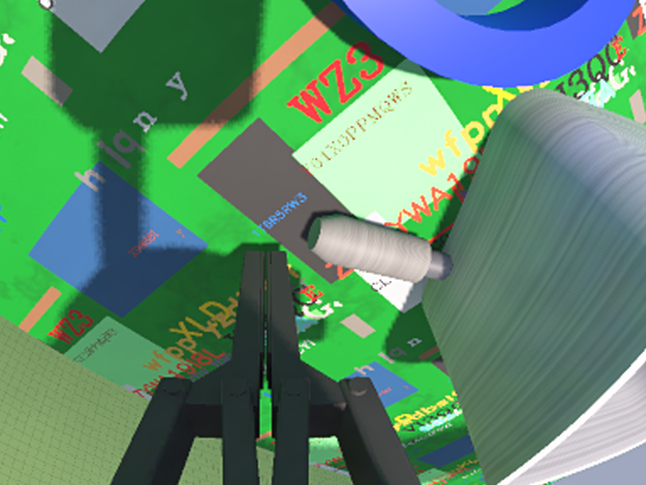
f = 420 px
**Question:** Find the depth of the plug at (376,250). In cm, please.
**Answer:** About 13.5 cm.

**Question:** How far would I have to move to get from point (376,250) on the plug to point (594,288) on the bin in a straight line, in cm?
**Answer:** About 6.9 cm.

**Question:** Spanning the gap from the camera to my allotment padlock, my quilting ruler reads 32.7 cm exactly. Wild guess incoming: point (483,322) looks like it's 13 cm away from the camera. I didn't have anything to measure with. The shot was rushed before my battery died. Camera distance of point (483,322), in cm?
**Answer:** About 12.9 cm.

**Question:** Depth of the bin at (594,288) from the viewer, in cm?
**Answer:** About 8.5 cm.

